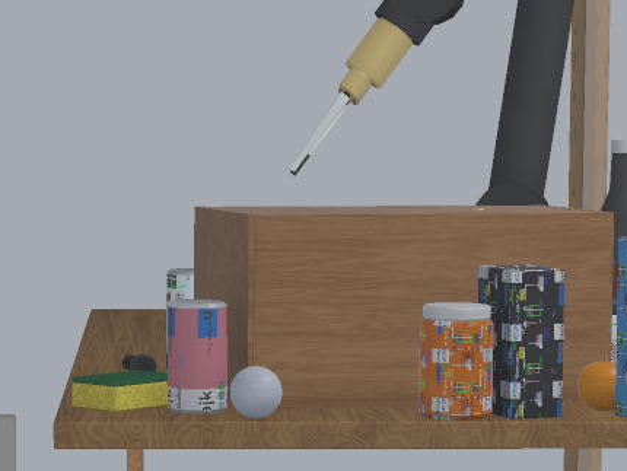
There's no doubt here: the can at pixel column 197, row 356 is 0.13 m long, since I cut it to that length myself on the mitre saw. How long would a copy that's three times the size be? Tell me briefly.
It works out to 0.39 m.

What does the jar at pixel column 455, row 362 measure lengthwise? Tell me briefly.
It's 0.13 m long.

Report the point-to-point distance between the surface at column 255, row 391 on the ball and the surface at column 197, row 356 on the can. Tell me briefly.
It comes to 0.1 m.

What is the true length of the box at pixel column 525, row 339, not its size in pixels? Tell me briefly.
0.17 m end to end.

